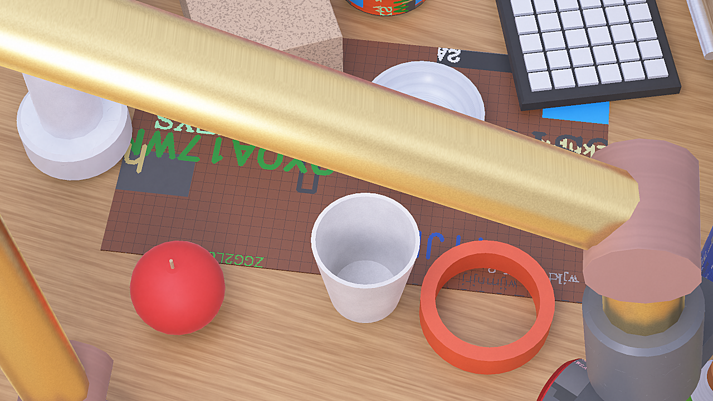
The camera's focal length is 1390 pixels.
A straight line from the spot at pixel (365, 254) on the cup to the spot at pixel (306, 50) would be 16 centimeters long.
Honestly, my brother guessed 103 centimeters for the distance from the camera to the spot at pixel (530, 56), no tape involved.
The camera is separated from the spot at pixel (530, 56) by 113 centimeters.
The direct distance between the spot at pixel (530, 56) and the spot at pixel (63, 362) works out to 49 centimeters.
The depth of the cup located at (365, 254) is 104 centimeters.
